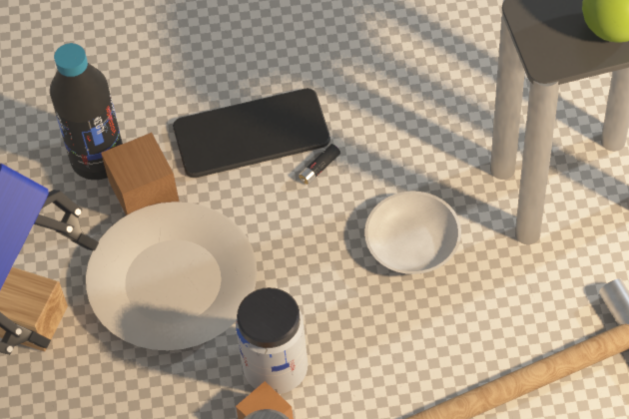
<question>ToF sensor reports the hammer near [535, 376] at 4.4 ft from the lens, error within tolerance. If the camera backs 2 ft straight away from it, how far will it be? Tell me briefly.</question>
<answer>That comes to 6.4 ft.</answer>
